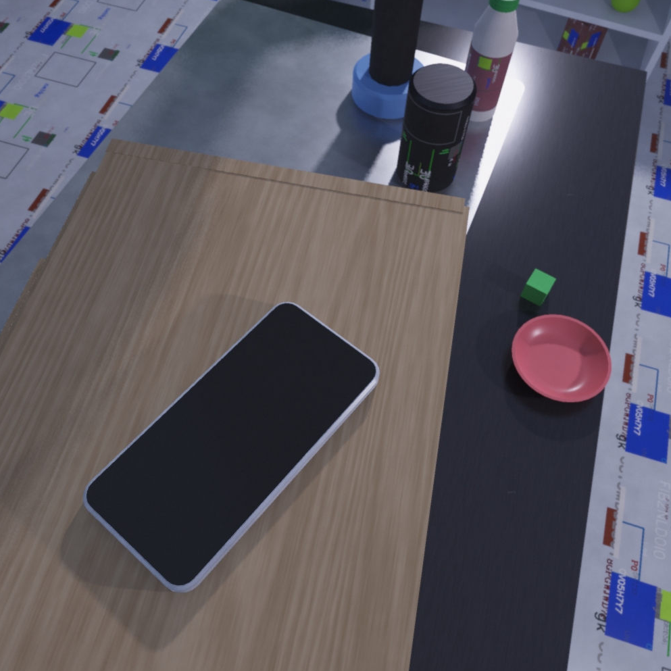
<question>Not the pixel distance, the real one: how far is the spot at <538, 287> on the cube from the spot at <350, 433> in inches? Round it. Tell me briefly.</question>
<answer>roughly 15 inches</answer>
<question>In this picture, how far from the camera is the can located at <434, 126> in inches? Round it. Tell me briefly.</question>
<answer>Depth: 25 inches.</answer>
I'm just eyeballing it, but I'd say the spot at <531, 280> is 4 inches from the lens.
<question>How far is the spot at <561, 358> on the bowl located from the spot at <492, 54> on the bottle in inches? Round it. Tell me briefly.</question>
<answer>Around 13 inches, point to point.</answer>
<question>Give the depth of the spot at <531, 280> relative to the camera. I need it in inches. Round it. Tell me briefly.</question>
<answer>26 inches, roughly.</answer>
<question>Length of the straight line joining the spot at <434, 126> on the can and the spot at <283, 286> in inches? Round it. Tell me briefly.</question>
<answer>Looks like 14 inches.</answer>
